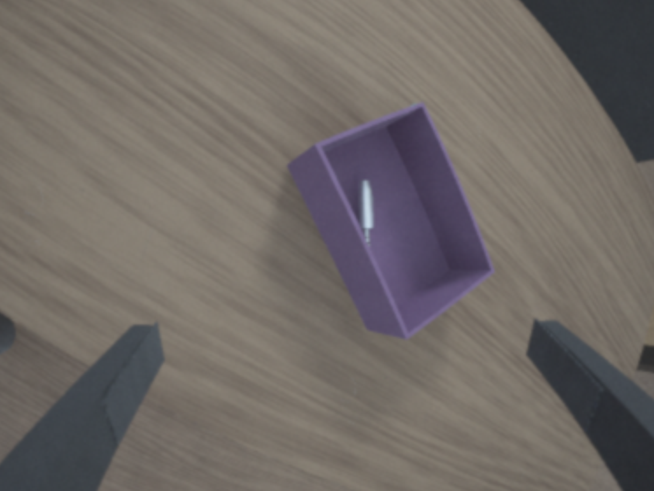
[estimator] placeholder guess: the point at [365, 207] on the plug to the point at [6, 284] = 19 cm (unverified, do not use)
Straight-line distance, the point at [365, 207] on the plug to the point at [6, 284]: 22.8 cm.
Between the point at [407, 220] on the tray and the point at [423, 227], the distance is 1.5 cm.
